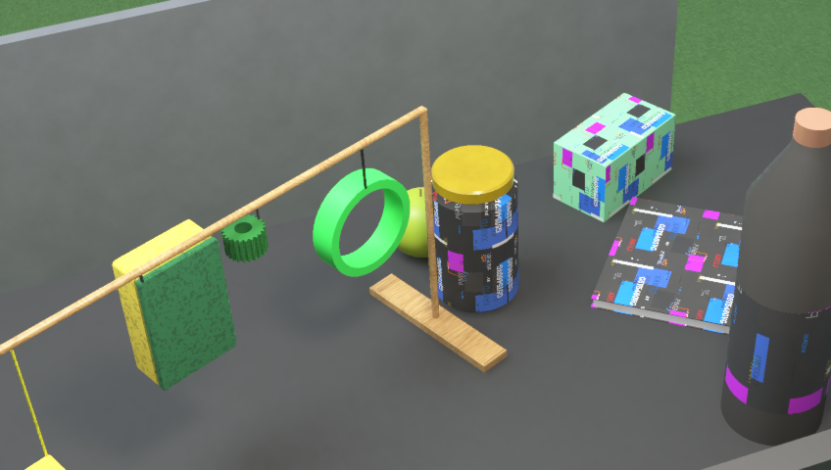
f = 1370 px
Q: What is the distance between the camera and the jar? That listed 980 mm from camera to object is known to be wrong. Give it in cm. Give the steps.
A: Actual span: about 7.8 cm
Edge pixels: (434, 231), (517, 226)
Apparent span = sqrt((517 - 434)^2 + (231 - 226)^2) = 83 px
Distance = focal length * actual span / apparent span = 1370 * 7.8 / 83 = 128.7 cm
